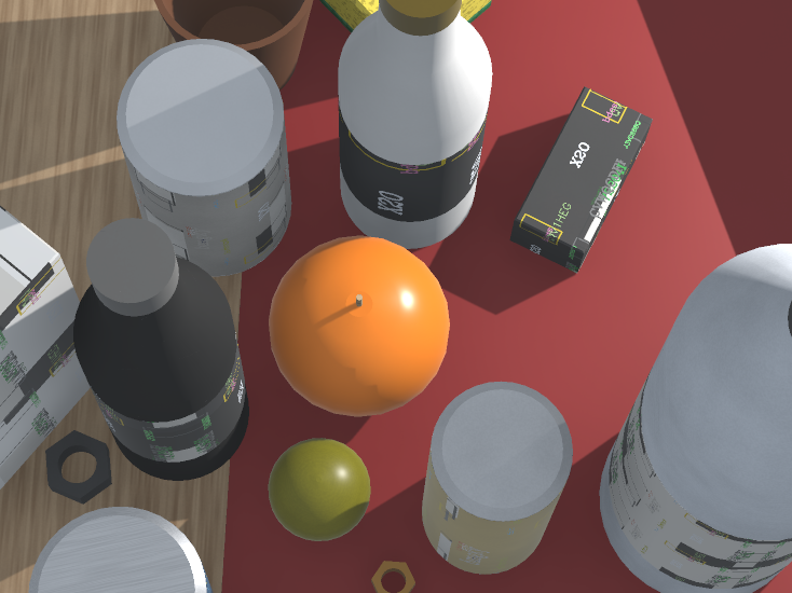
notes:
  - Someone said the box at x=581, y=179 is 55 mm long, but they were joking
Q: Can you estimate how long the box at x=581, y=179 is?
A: I make the box at x=581, y=179 about 74 mm.
